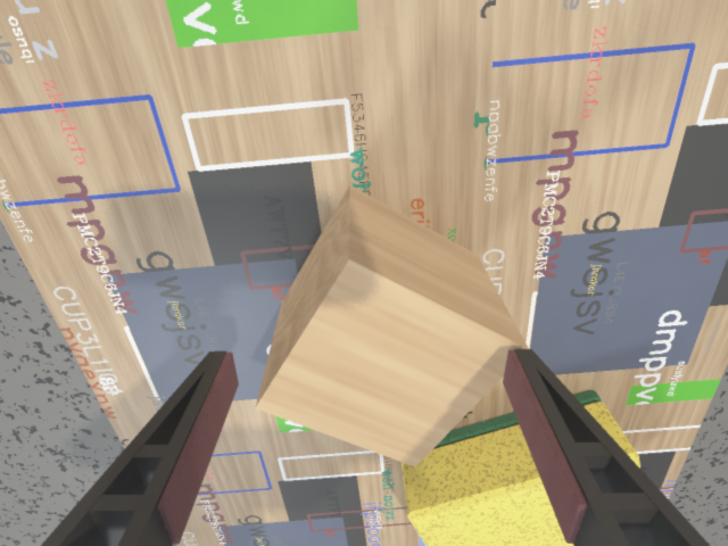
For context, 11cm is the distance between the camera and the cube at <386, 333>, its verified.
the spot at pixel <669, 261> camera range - 16cm
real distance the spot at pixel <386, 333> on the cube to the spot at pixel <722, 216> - 14cm
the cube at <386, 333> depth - 11cm
